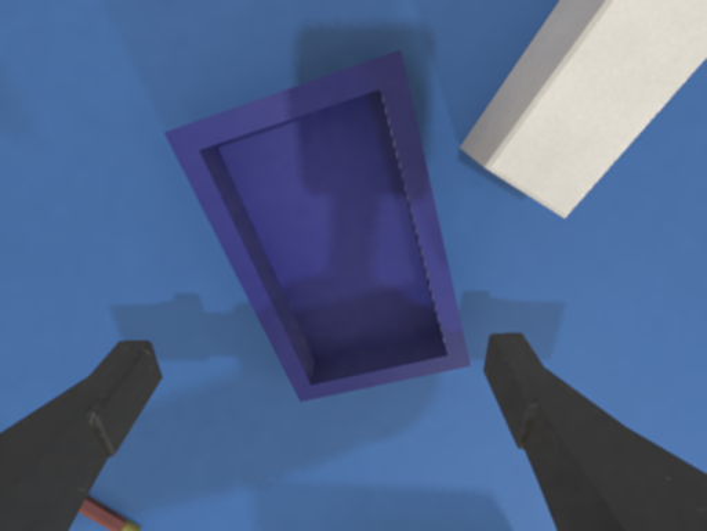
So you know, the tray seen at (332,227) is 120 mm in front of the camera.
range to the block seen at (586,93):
79 mm
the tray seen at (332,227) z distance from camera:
120 mm
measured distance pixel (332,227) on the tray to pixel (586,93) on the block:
73 mm
